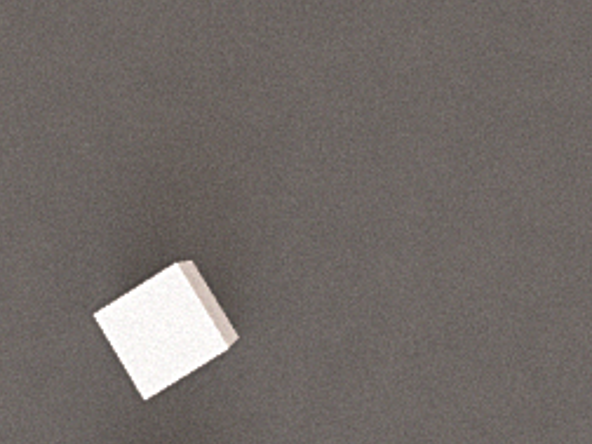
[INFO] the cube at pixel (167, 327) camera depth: 10 inches
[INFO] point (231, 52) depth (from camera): 11.2 inches
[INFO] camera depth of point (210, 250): 11.2 inches
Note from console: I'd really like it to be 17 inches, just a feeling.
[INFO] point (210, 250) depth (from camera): 11.2 inches
